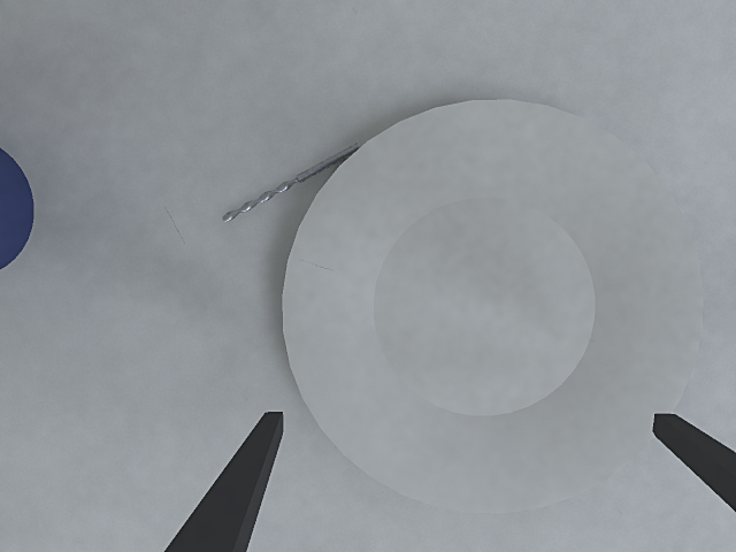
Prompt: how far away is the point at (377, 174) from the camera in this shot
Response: 18.2 cm

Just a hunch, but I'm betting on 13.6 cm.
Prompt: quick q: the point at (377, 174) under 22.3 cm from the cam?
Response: yep

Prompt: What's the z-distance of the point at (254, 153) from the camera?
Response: 19.7 cm

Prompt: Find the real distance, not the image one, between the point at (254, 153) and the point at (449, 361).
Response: 11.1 cm

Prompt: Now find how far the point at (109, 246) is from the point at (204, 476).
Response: 10.1 cm

